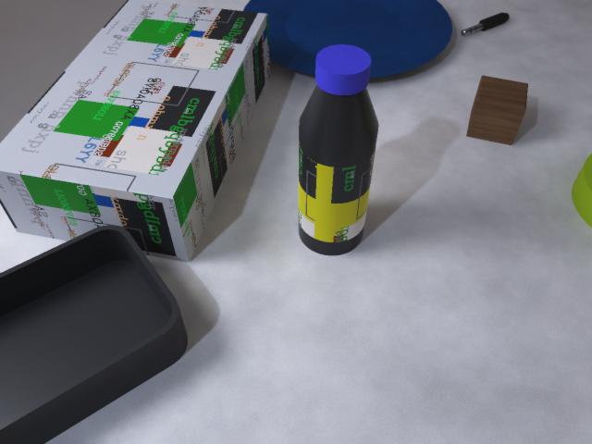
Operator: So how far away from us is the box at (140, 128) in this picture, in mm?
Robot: It's about 376 mm away.
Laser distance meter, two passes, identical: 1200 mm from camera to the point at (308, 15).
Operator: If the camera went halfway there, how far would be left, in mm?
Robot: Going by the figure you gave, it's 600 mm.
